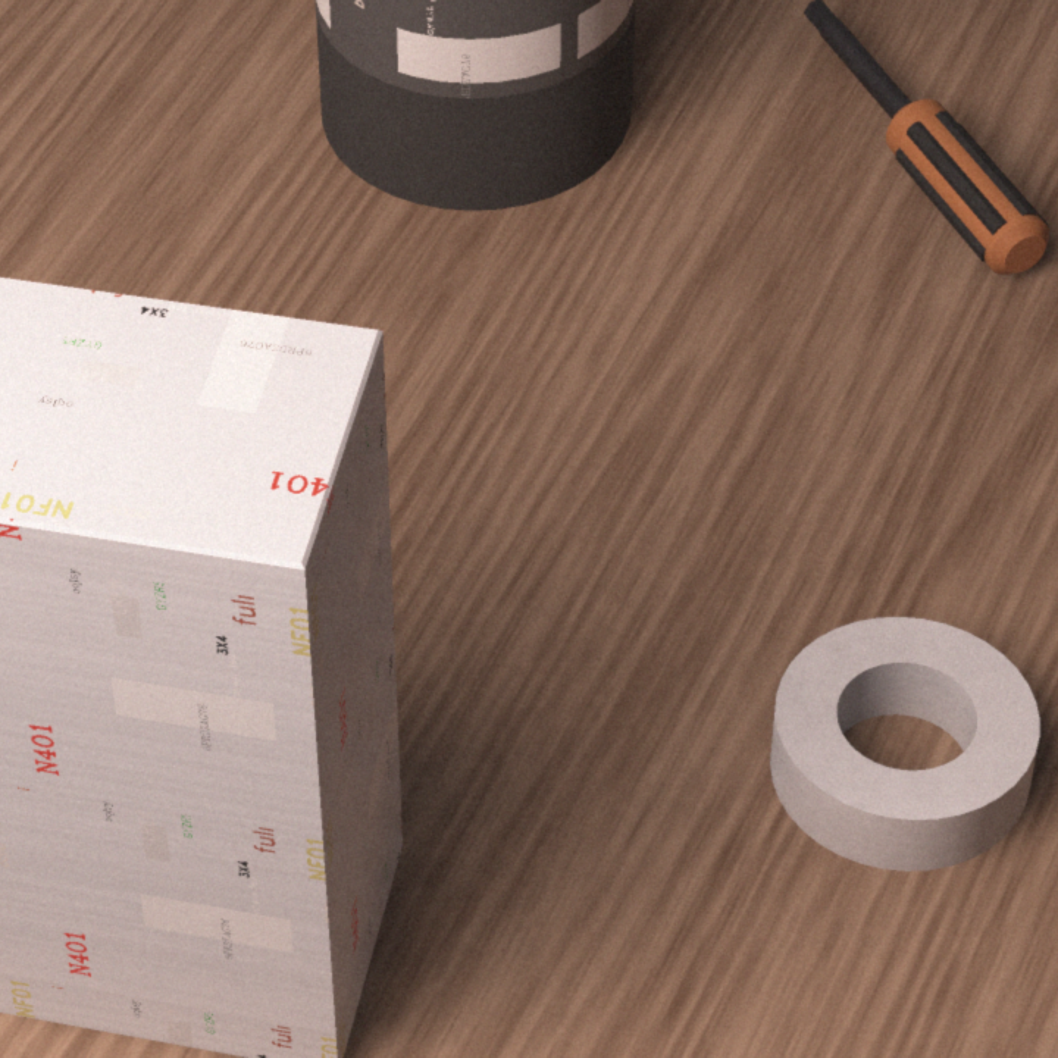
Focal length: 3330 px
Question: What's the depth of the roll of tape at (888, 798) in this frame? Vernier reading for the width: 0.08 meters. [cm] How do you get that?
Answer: True size = 8.0 cm (from the question)
Endpoints: (772, 730), (1034, 757)
Apparent size = √((1034 − 772)² + (757 − 730)²) = 263 px
Depth = focal length × true size / apparent size = 3330 × 8.0 / 263 = 101.3 cm
